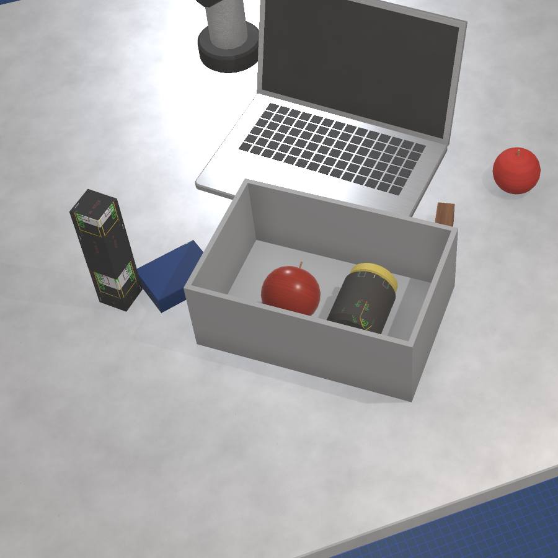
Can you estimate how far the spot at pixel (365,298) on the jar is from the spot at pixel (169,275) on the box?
Around 0.29 m
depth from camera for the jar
Around 1.46 m
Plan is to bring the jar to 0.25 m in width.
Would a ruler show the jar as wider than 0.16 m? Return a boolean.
False
